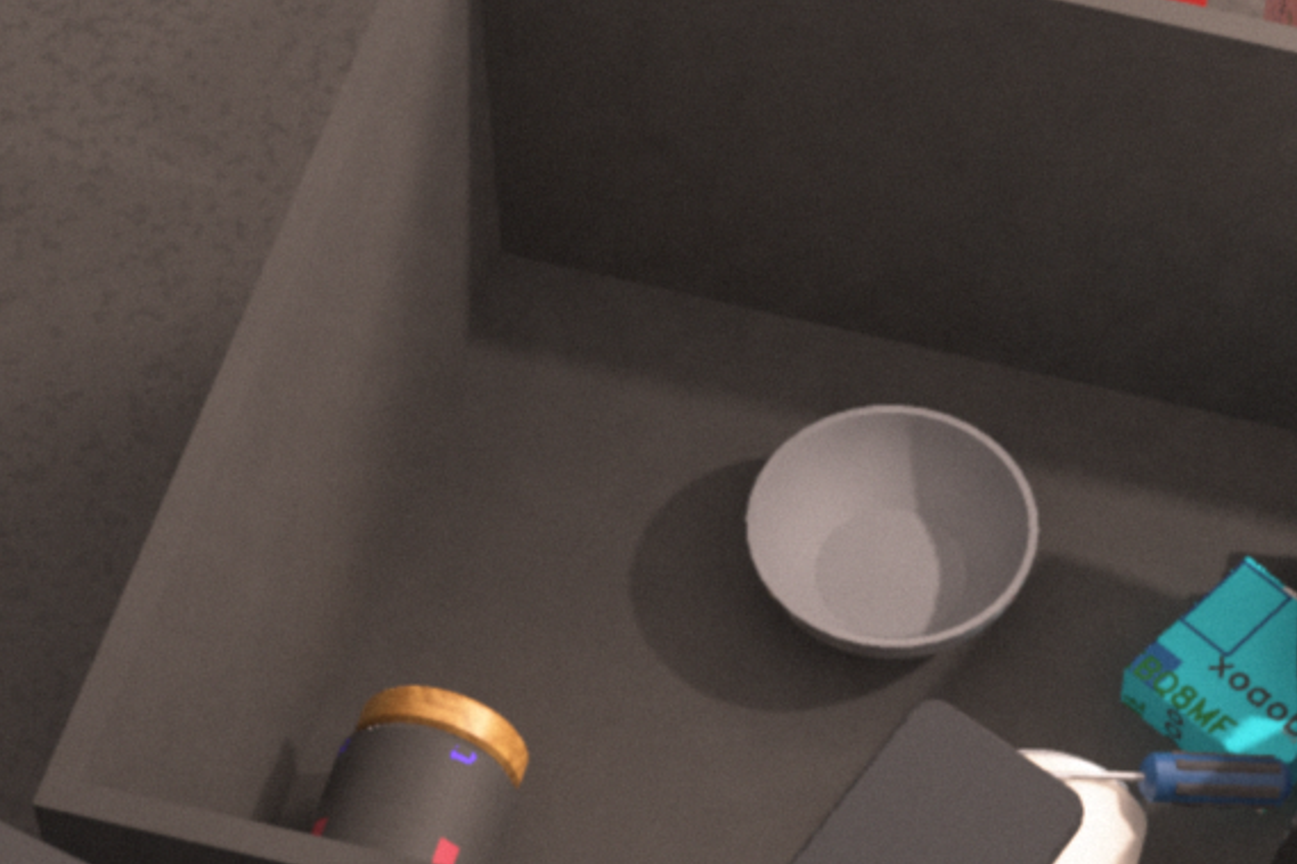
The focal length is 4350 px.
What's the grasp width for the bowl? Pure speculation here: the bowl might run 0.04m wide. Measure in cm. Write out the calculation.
Distance from the camera ≈ 159.8 cm
Edges: (748, 532), (1036, 532)
Size in the image = 1036 - 748 = 288 px
Actual size = distance from the camera * size in the image / focal length = 159.8 * 288 / 4350 = 10.6 cm
